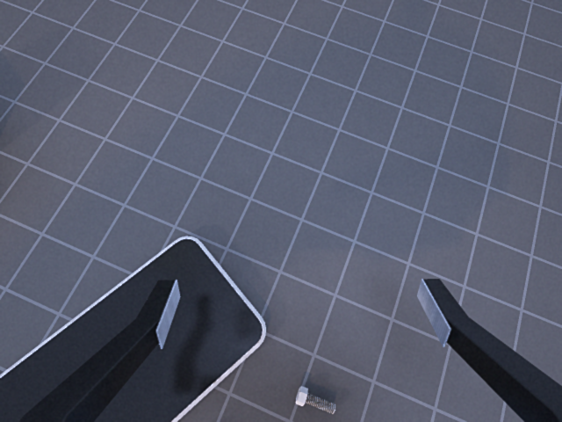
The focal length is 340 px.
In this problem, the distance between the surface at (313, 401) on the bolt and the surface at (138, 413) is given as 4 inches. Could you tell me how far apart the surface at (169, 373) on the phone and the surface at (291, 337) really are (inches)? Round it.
3 inches.
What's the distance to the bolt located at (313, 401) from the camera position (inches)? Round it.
8 inches.
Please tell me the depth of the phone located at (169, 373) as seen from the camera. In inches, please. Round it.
8 inches.
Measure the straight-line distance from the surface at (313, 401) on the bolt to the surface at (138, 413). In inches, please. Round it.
4 inches.
